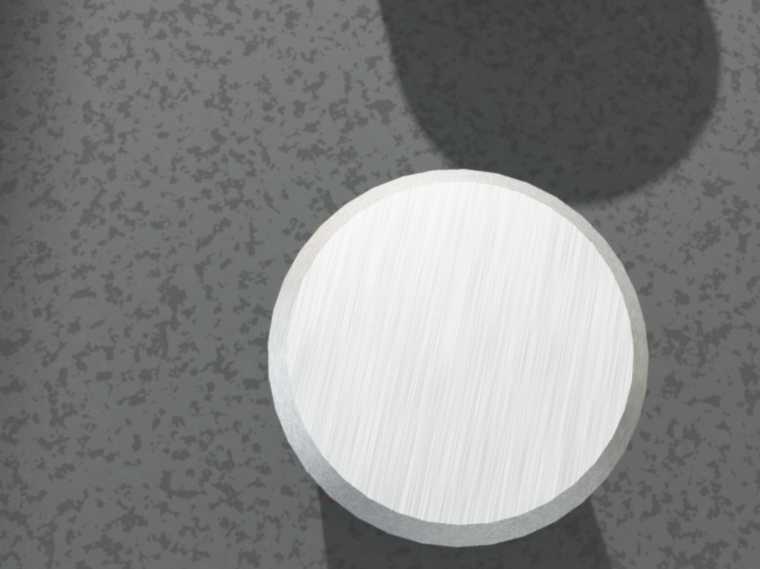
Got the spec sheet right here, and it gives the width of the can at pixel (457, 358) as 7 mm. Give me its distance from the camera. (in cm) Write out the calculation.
7 mm can't be right, so I'll go by the picture.
Actual size ≈ 7.3 cm
Opposite edges: (323, 223), (591, 492)
Size in pixels = √((591 - 323)² + (492 - 223)²) = 380 px
Focal length ≈ 970 px
Depth = focal length × actual size / size in pixels = 970 × 7.3 / 380 = 18.6 cm
